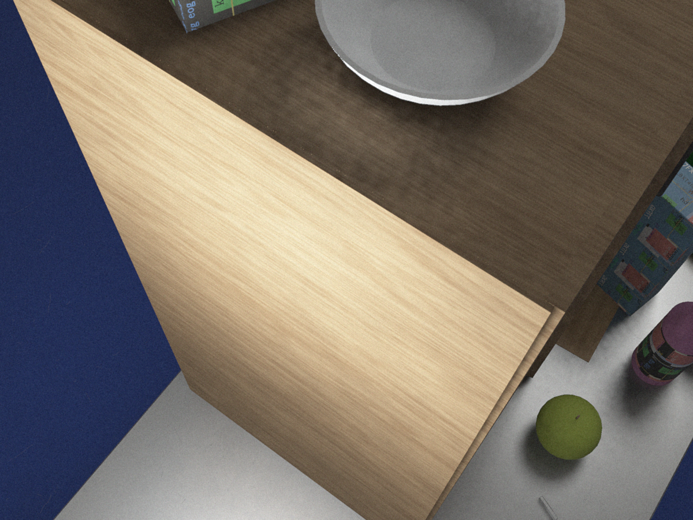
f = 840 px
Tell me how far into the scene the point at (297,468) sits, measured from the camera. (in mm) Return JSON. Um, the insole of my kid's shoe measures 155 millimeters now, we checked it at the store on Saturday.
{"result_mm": 1008}
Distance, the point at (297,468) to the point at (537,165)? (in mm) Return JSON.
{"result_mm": 703}
